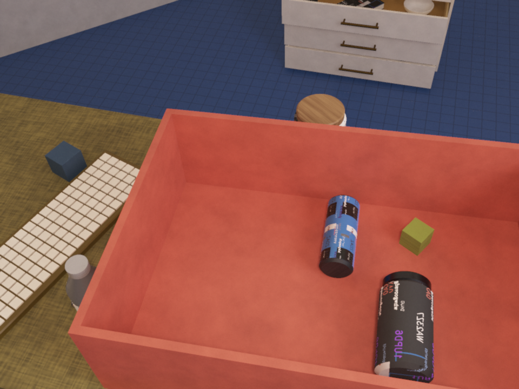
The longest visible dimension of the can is 138 millimeters.
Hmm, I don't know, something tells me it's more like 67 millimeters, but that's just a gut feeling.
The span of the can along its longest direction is 138 millimeters.
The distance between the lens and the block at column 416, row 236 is 897 millimeters.
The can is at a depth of 881 millimeters.
